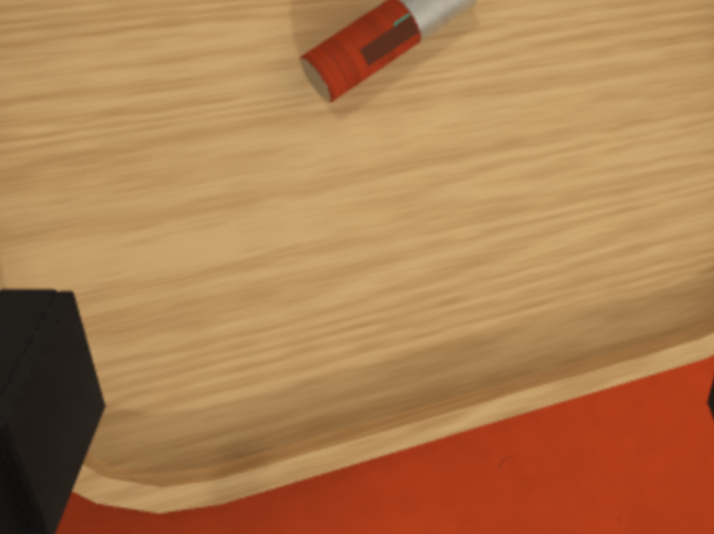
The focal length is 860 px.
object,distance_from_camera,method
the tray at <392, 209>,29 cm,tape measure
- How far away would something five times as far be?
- 145 cm
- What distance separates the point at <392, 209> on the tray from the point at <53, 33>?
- 11.7 cm
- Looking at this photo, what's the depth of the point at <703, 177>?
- 32 cm
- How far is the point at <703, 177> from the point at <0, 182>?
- 24.4 cm
